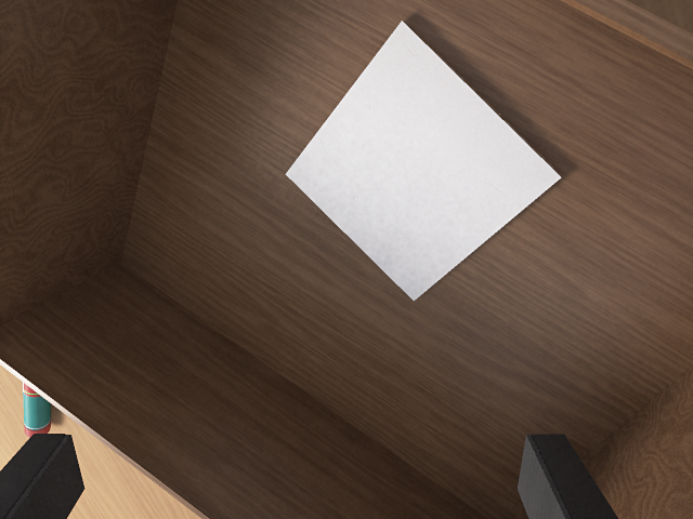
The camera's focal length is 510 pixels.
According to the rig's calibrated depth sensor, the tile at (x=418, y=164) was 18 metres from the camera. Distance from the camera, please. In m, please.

That 18 metres doesn't fit this picture. I'd estimate 0.171 metres.

